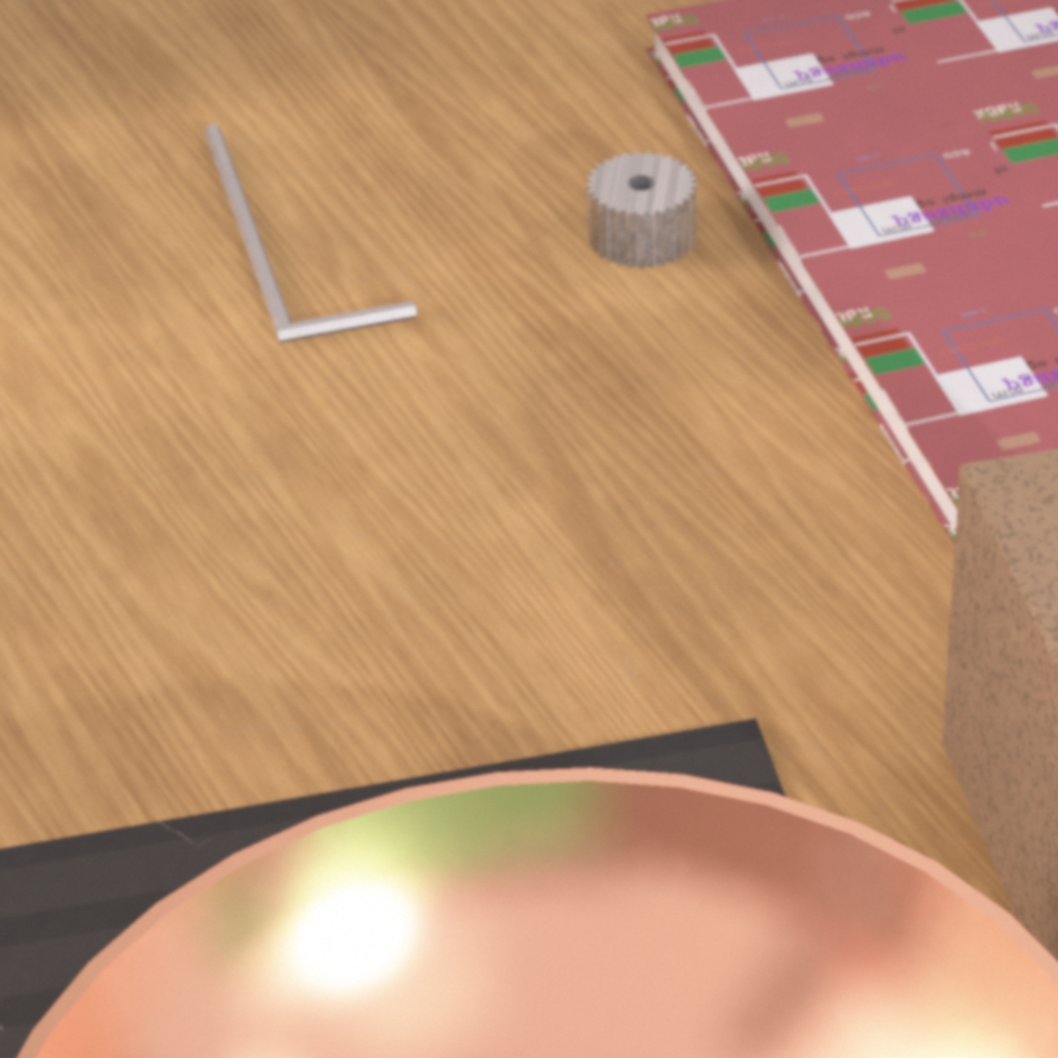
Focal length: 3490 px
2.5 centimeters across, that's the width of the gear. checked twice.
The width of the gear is 2.5 centimeters.
